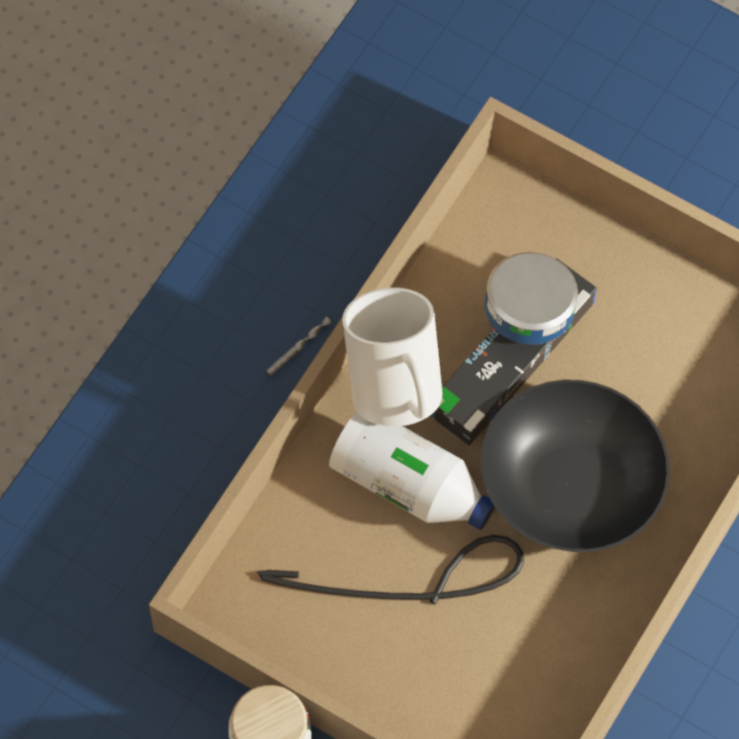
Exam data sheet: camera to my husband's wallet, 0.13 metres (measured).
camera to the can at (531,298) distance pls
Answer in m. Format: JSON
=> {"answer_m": 2.79}
